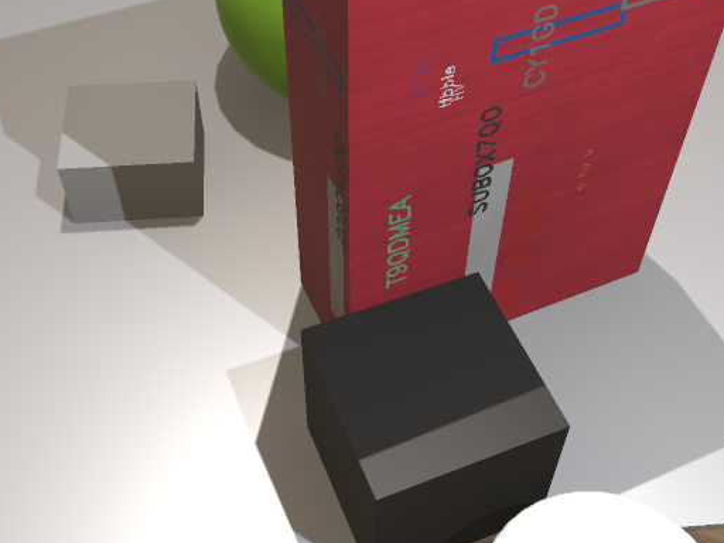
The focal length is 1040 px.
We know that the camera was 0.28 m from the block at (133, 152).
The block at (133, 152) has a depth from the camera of 0.28 m.
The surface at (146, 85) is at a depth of 0.296 m.
